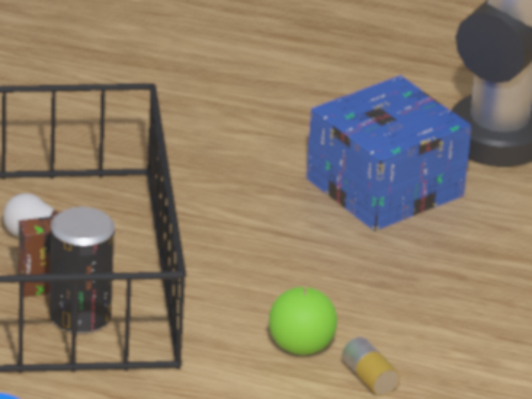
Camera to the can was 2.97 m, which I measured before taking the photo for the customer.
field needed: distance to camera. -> 2.97 m
